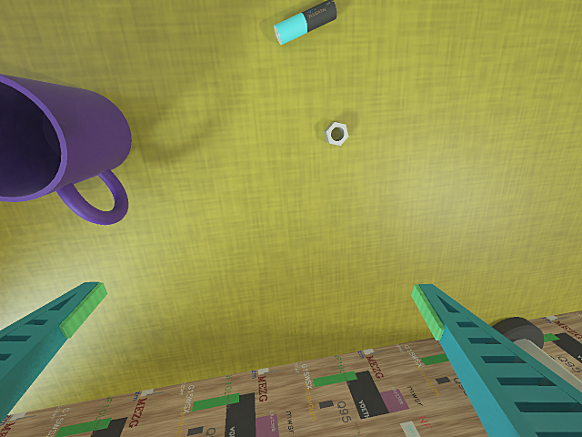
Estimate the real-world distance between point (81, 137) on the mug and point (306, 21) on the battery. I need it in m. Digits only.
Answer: 0.182
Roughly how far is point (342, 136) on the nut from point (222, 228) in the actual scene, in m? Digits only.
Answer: 0.149
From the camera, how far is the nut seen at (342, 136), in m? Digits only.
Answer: 0.256
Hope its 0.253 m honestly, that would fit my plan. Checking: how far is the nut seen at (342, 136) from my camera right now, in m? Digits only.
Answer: 0.256
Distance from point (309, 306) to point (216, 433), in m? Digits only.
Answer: 0.27
